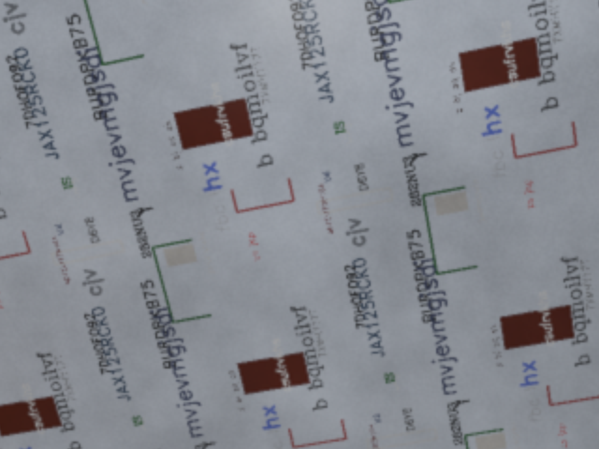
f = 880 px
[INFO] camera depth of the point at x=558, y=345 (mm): 301
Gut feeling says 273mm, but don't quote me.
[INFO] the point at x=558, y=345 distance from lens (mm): 301
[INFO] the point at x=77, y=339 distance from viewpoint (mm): 301
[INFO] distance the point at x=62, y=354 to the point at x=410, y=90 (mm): 149
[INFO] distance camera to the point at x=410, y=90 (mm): 272
